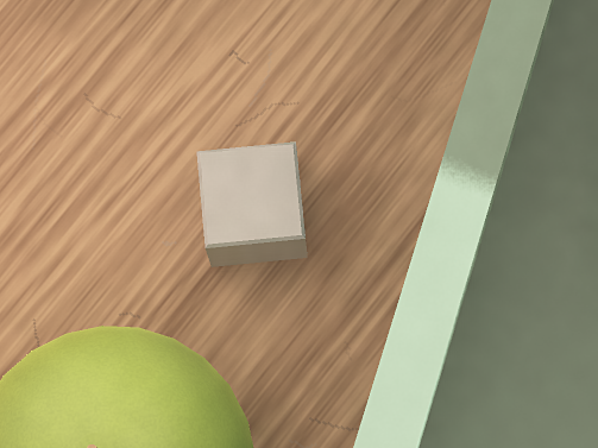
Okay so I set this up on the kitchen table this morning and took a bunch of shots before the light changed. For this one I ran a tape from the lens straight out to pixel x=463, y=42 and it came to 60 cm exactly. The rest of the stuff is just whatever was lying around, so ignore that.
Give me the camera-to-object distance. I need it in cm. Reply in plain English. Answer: It's 60 cm away.
